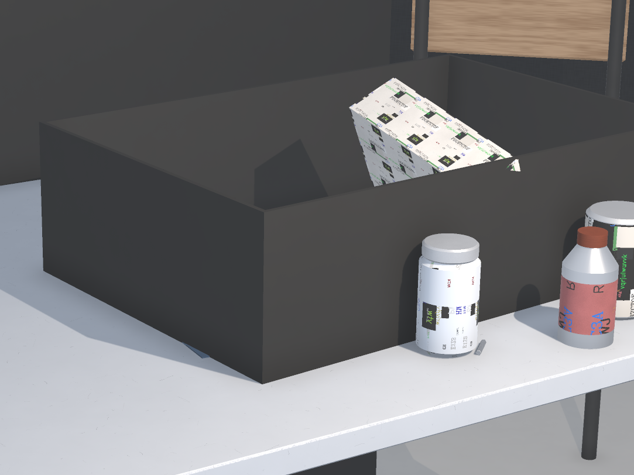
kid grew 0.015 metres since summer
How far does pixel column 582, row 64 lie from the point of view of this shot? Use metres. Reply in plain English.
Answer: 4.58 metres.
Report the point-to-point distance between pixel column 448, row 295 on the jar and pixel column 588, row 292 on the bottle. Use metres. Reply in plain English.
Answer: Roughly 0.15 metres.
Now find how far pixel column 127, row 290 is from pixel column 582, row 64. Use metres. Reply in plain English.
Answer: About 2.86 metres apart.
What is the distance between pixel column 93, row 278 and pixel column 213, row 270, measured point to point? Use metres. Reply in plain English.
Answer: About 0.23 metres apart.
